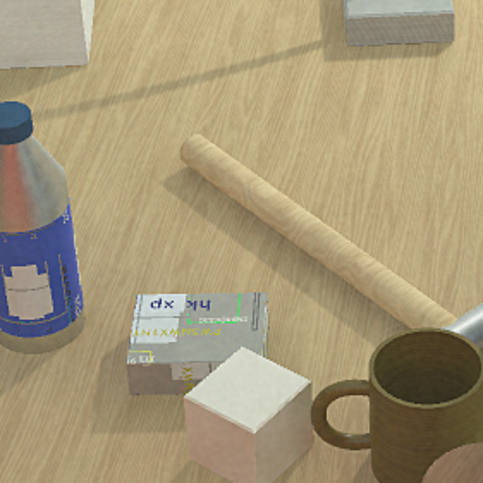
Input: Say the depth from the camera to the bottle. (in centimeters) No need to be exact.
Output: ~122 cm
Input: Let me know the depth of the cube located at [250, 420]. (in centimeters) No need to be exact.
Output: ~115 cm
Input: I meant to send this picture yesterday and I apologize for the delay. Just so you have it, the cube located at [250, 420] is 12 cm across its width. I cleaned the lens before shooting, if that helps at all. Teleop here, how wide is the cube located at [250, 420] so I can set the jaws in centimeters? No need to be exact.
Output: 12 cm
